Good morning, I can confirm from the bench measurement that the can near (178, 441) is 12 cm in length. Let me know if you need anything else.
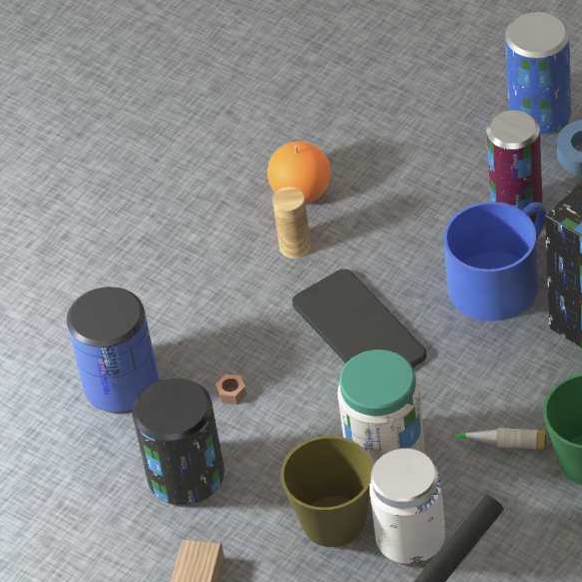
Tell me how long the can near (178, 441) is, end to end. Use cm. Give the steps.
Real size ≈ 12.0 cm (your figure)
So the length is 12.0 cm.
